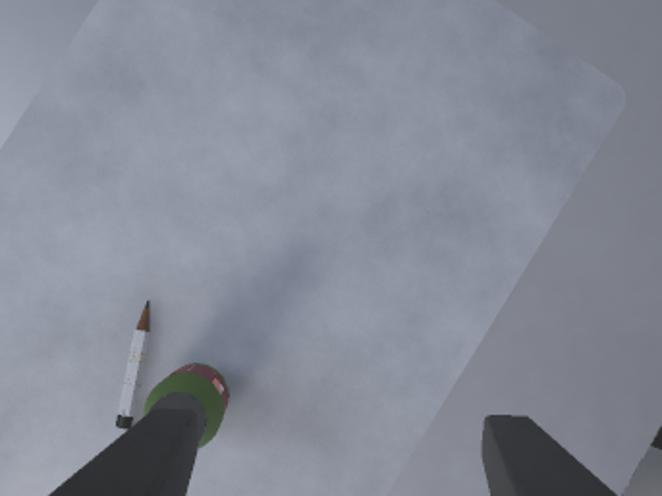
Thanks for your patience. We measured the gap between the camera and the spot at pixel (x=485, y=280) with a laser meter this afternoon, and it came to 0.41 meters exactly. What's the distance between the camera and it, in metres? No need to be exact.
0.41 meters
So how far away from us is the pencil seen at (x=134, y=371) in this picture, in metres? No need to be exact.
0.38 meters
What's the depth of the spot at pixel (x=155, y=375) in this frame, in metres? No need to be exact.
0.39 meters
